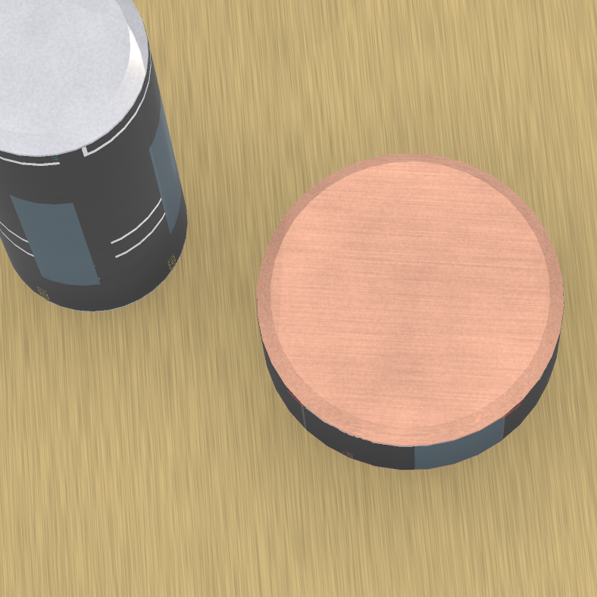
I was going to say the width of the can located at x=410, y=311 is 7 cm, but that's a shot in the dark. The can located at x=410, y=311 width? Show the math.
Distance ≈ 79.6 cm
Edge pixels: (257, 289), (560, 333)
Apparent size = √((560 - 257)² + (333 - 289)²) = 306 px
Focal length ≈ 2890 px
Actual size = distance · apparent size / focal length = 79.6 · 306 / 2890 = 8.4 cm
